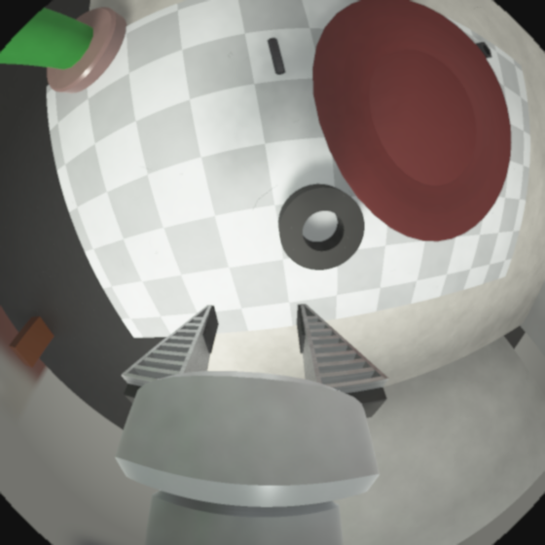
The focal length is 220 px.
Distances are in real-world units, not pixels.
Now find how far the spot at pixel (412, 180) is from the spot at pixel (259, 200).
130mm.
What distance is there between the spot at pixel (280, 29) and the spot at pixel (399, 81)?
99mm.
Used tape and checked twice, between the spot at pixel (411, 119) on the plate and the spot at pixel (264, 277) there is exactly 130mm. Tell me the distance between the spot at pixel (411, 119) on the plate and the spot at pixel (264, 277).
130mm.
